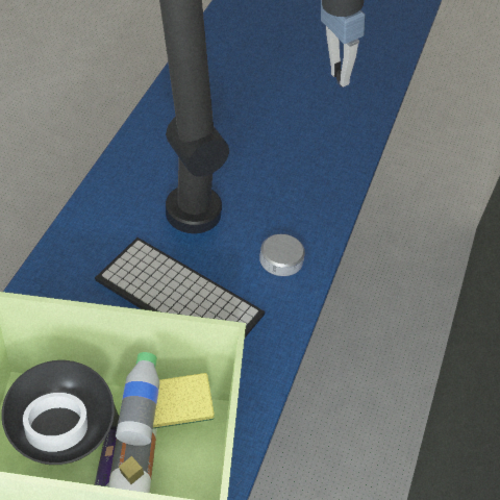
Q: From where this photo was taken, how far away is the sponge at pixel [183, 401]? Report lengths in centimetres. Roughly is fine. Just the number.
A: 124
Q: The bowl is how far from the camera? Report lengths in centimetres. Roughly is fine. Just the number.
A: 124
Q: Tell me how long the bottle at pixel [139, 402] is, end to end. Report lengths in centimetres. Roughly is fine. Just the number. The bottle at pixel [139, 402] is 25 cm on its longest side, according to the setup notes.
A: 25
